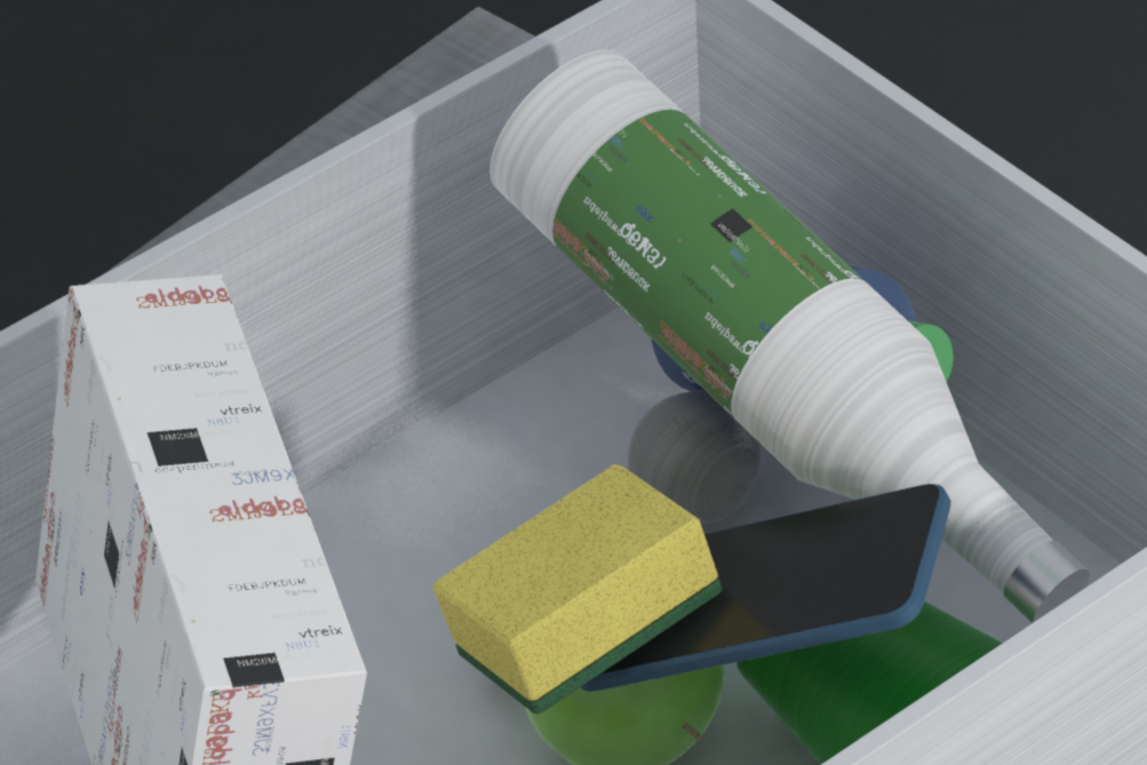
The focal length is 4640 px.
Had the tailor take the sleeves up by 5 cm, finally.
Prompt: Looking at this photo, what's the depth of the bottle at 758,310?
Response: 183 cm

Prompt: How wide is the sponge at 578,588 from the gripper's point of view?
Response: 7 cm

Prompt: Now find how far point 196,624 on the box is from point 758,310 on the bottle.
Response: 31 cm

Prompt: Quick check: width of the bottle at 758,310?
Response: 7 cm

